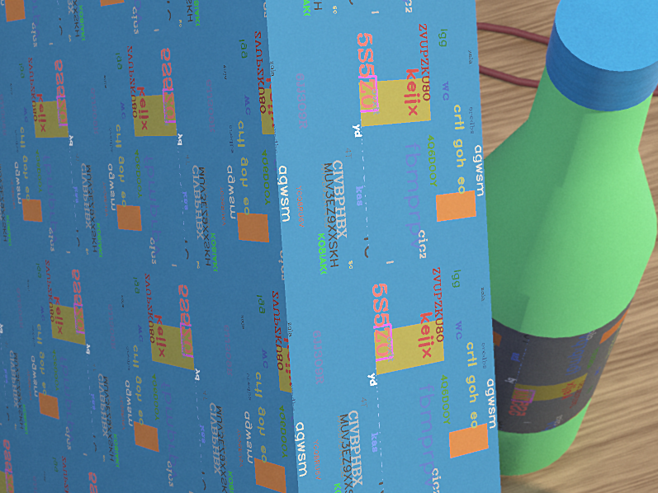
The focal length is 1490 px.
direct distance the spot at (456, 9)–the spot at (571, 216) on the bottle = 4.2 inches
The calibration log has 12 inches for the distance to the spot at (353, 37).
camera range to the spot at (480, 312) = 13 inches
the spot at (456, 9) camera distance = 12.6 inches
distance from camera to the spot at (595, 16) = 14.4 inches
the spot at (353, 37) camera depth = 12 inches
